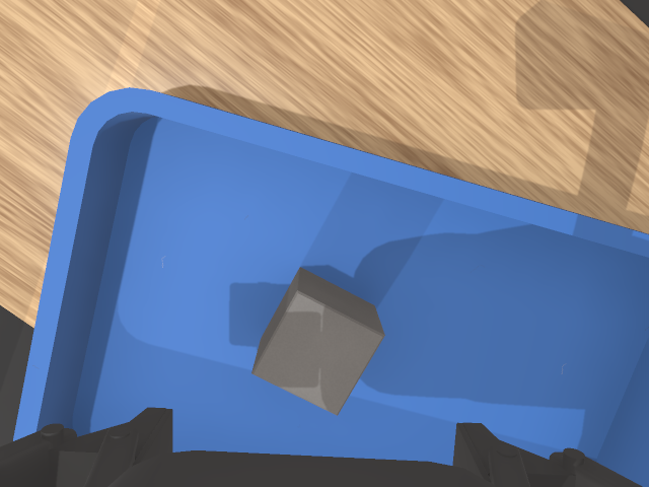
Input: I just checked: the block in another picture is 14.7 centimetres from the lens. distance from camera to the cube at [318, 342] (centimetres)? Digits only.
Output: 20.2
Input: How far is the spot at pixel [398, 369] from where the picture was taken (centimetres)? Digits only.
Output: 24.4
